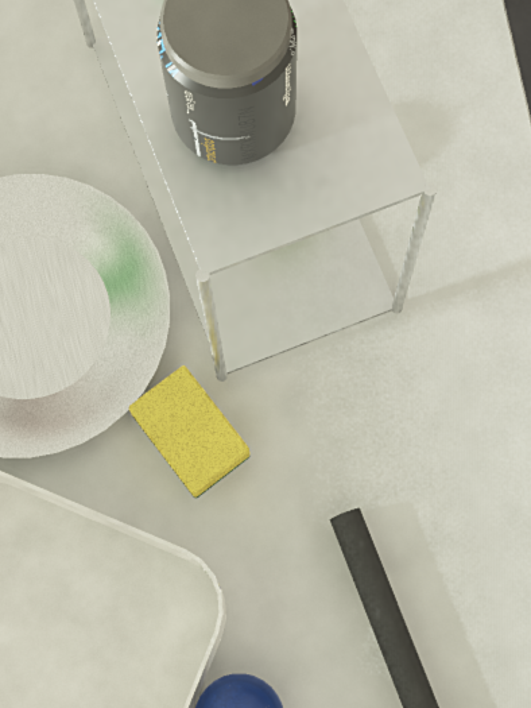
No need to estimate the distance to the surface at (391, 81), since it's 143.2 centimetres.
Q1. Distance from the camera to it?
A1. The distance between the lens and the surface at (391, 81) is 143.2 centimetres.

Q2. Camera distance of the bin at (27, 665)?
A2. The bin at (27, 665) is at a depth of 130.5 centimetres.

